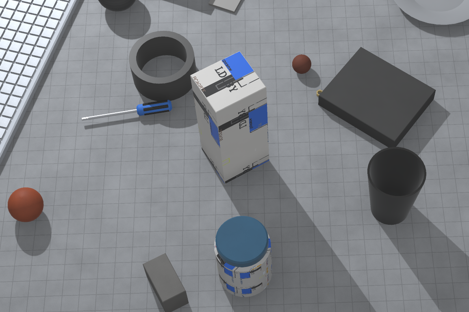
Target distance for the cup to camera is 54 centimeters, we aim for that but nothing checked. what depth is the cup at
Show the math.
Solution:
True size ≈ 7.7 cm
Endpoints: (367, 171), (416, 197)
Size in the image = √((416 - 367)² + (197 - 171)²) = 55 px
Focal length ≈ 970 px
Depth = focal length · true size / size in the image = 970 · 7.7 / 55 = 135.8 cm
